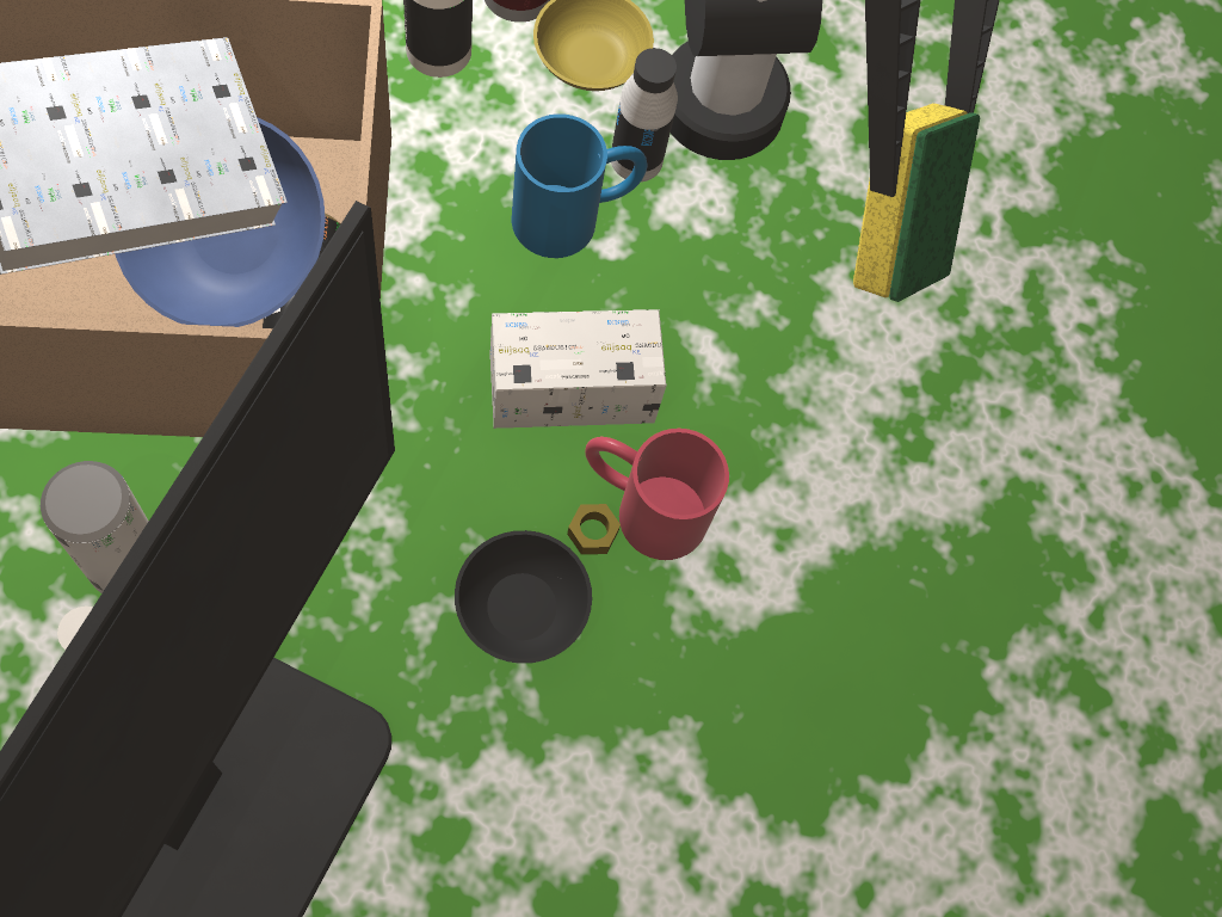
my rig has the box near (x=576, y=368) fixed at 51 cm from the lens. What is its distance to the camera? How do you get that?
Distance = 51.0 cm, as given
No estimate is needed, so the answer is 51.0 cm.
